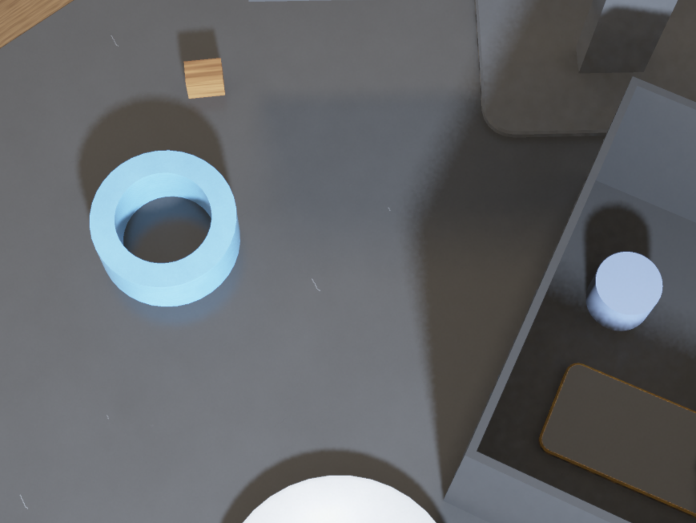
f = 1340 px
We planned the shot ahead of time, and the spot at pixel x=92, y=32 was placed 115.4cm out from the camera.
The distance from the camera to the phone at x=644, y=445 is 102.9cm.
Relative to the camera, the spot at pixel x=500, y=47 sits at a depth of 114.4cm.
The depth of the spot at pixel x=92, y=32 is 115.4cm.
